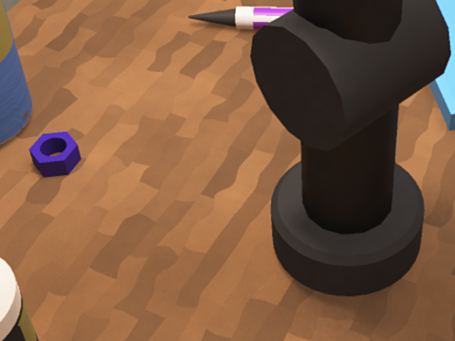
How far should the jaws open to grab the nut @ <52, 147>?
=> 0.029 m
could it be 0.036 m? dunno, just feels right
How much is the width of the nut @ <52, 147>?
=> 0.029 m
